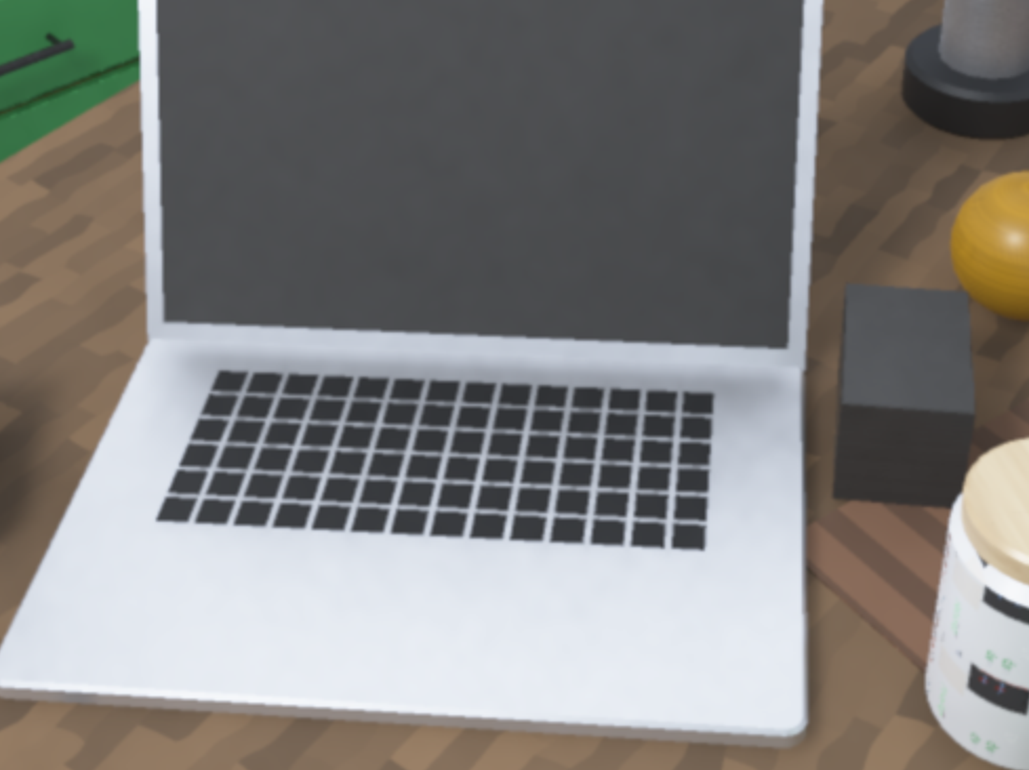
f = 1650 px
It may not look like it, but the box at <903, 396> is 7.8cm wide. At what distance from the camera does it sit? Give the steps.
Physical size = 7.8 cm (given)
Edge pixels: (838, 392), (973, 401)
Size in the image = sqrt((973 - 838)^2 + (401 - 392)^2) = 135 px
Distance = focal length * physical size / size in the image = 1650 * 7.8 / 135 = 95.3 cm
